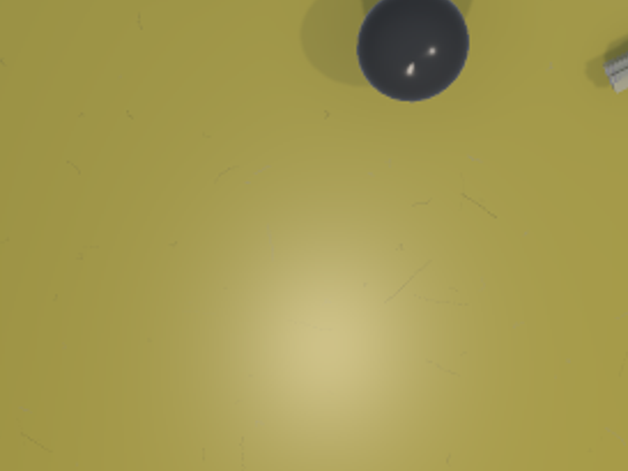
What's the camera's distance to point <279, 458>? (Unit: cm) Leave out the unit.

51

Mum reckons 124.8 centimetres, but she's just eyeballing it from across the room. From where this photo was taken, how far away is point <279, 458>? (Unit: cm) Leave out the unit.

51

